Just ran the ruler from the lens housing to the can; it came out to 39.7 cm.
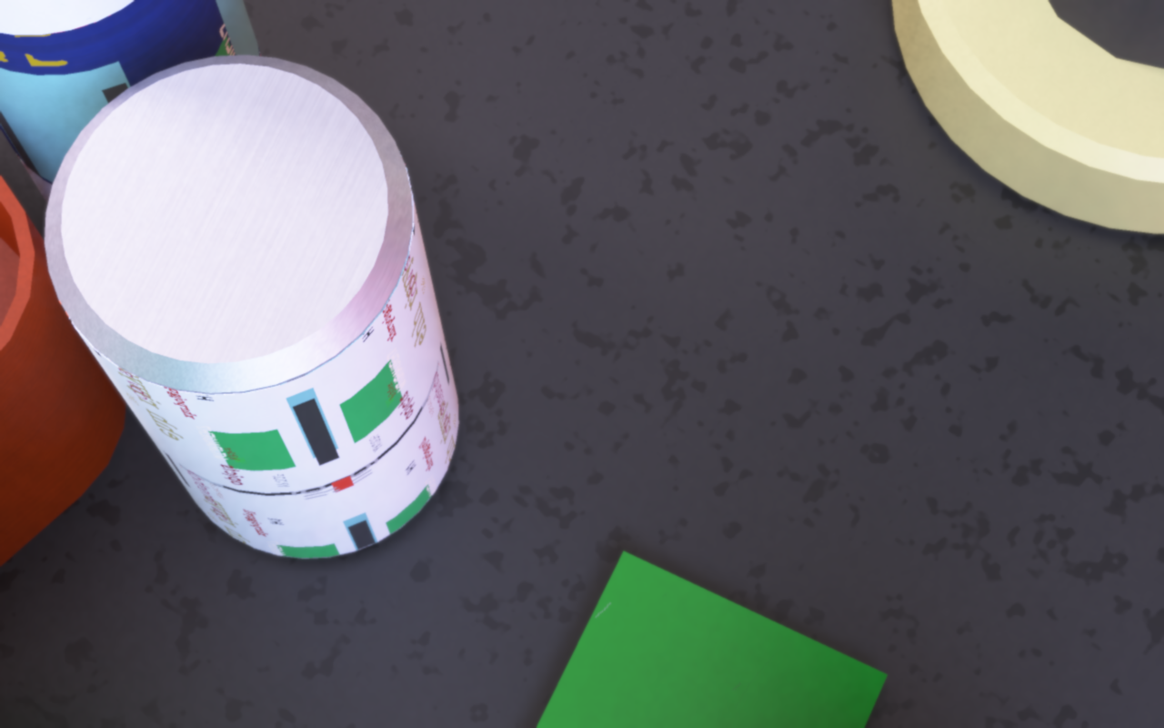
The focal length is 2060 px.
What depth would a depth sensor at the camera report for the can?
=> 39.7 cm
